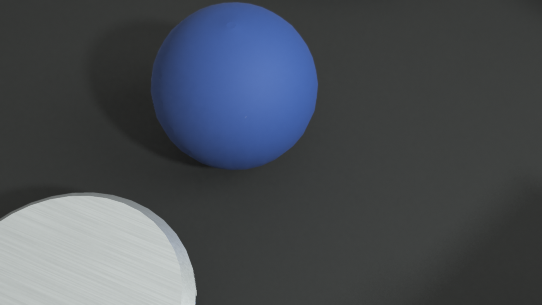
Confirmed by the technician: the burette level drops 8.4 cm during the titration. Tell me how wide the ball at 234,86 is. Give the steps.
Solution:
Depth ≈ 25.7 cm
Endpoints: (159, 48), (308, 123)
Apparent span = sqrt((308 - 159)^2 + (123 - 48)^2) = 167 px
Focal length ≈ 670 px
True span = depth * apparent span / focal length = 25.7 * 167 / 670 = 6.4 cm
